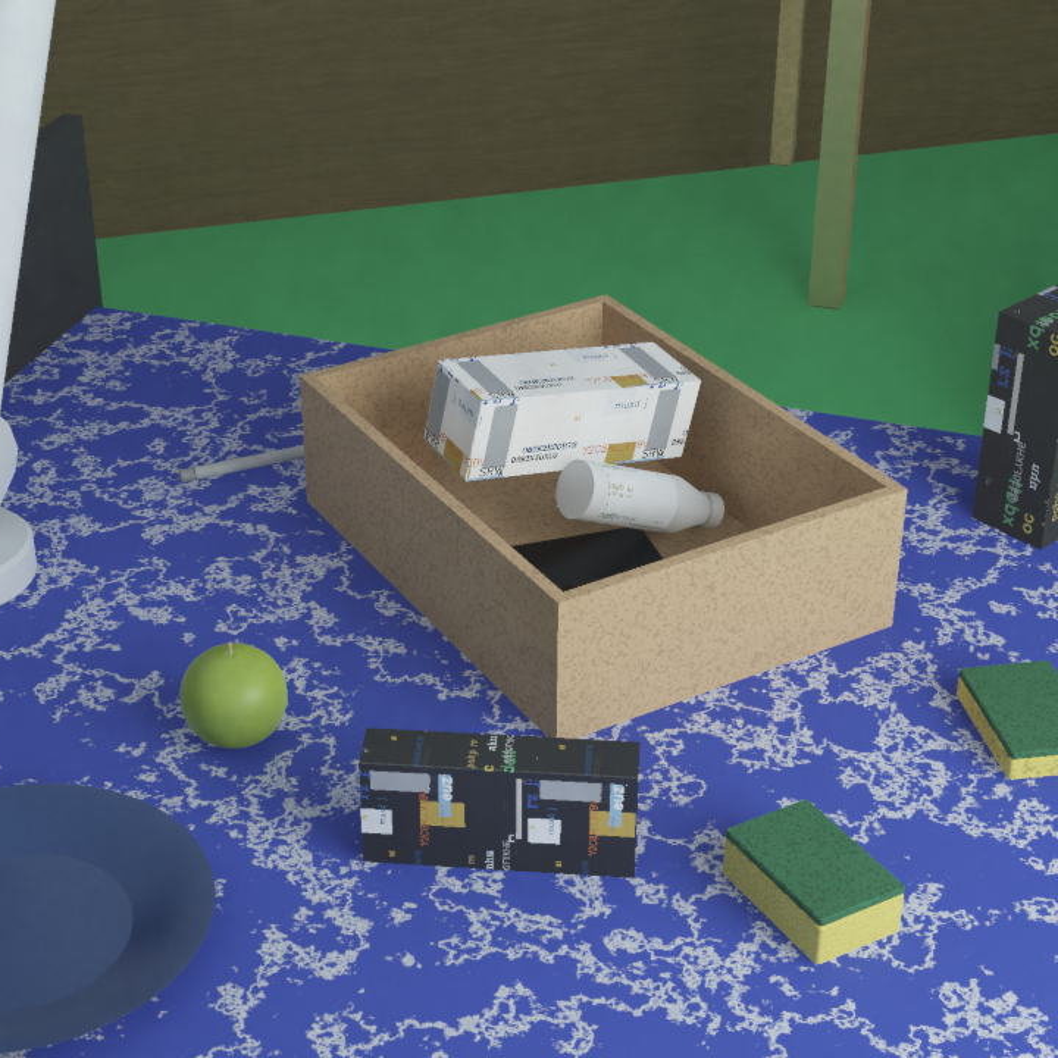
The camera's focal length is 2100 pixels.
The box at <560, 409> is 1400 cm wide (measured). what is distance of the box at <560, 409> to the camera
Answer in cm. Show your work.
1400 cm can't be right, so I'll go by the picture.
Real size: about 9.3 cm
Endpoints: (557, 350), (567, 462)
Size in pixels = sqrt((567 - 557)^2 + (462 - 350)^2) = 112 px
Distance from the camera = focal length * real size / size in pixels = 2100 * 9.3 / 112 = 174.4 cm
